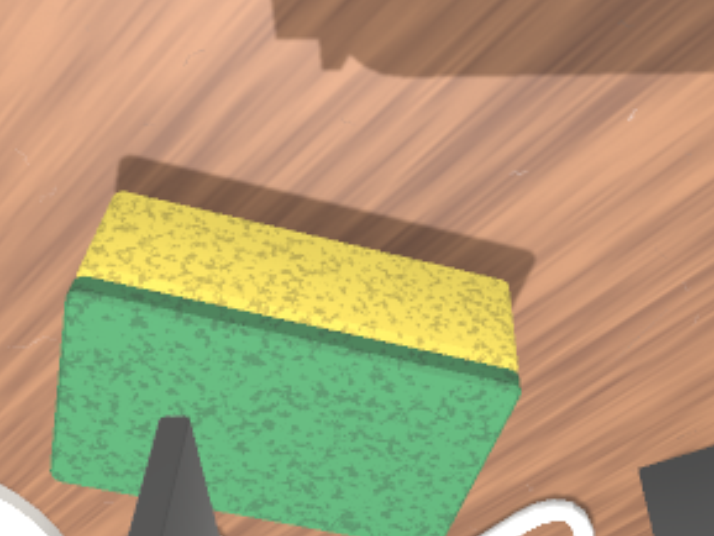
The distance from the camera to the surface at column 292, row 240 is 19.2 centimetres.
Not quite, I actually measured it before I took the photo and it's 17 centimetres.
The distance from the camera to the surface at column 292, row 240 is 17 centimetres.
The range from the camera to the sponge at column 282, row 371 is 15.6 centimetres.
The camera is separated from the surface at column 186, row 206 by 17 centimetres.
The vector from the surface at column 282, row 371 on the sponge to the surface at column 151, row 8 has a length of 6.4 centimetres.
